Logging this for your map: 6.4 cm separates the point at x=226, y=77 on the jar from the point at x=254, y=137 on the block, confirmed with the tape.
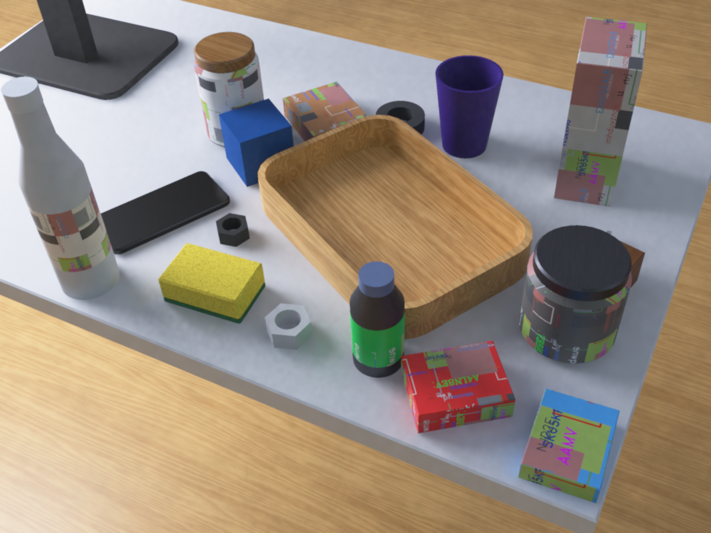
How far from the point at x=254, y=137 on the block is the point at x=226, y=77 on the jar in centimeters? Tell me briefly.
6.4 cm, as you mentioned.
